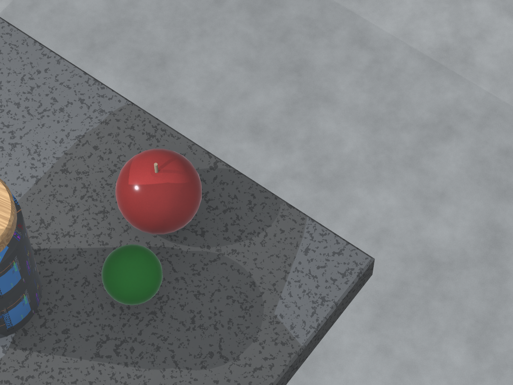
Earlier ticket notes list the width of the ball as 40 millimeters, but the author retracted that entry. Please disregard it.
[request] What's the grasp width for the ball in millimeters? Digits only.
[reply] 42
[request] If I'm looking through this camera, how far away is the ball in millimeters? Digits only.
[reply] 1043
